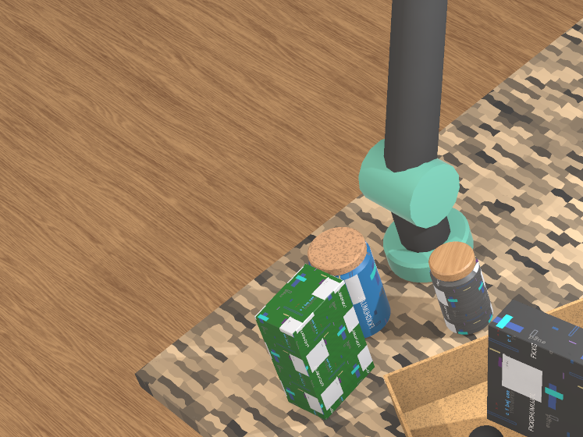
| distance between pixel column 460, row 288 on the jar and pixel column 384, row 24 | 1.7 m |
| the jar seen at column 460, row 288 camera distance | 2.9 m |
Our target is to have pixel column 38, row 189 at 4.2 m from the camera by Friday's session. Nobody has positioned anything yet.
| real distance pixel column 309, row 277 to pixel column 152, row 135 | 1.7 m |
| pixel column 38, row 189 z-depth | 4.5 m |
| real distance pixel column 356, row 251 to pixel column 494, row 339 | 0.3 m |
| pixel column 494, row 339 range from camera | 2.8 m |
